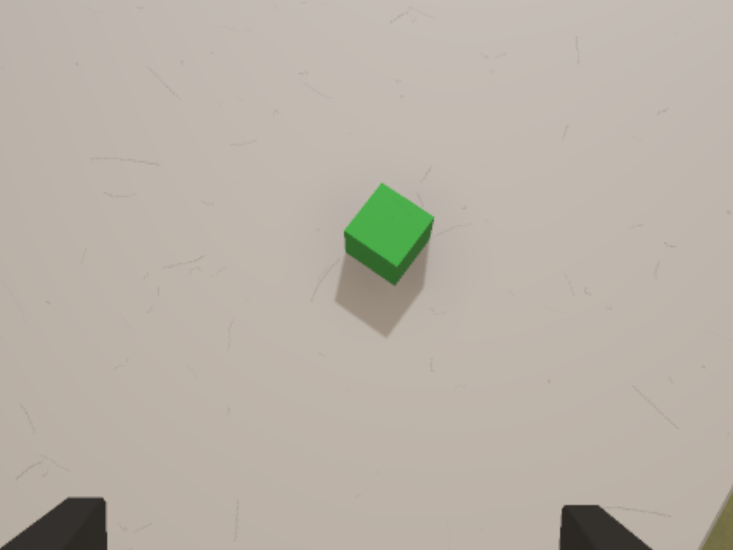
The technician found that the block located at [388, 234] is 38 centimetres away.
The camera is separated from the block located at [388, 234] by 38 centimetres.
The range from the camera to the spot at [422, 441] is 38.1 centimetres.
